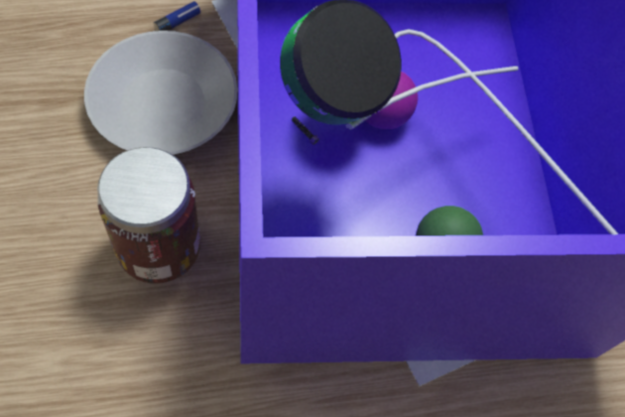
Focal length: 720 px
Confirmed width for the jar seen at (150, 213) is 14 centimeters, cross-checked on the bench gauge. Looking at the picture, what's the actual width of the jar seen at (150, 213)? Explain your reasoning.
Physical span ≈ 14.0 cm (given)
Answer: 14.0 cm
